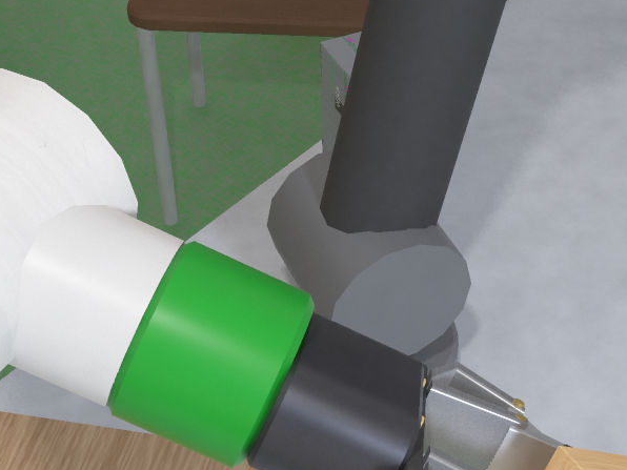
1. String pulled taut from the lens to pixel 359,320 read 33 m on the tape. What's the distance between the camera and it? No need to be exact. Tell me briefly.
That 33 m doesn't fit this picture. I'd estimate 33 inches.
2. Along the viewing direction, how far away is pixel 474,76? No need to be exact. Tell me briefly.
Approximately 31 inches.
